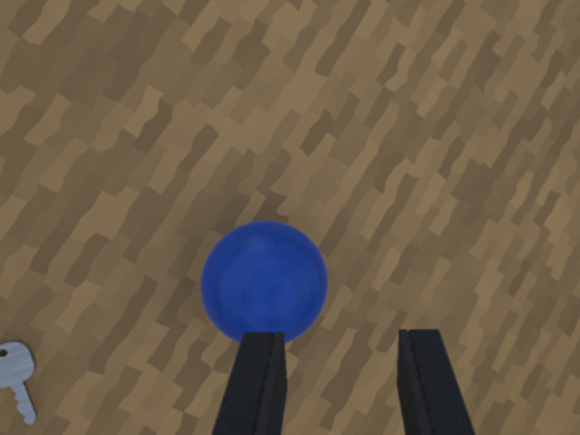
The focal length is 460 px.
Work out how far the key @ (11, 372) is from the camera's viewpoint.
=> Approximately 25.2 centimetres.
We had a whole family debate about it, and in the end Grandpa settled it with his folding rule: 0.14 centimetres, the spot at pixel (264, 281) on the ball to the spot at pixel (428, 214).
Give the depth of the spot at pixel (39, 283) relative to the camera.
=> Approximately 25.5 centimetres.
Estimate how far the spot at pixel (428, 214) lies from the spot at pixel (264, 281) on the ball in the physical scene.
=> About 13.5 centimetres, going by the photo. Is 0.14 centimetres a typo?
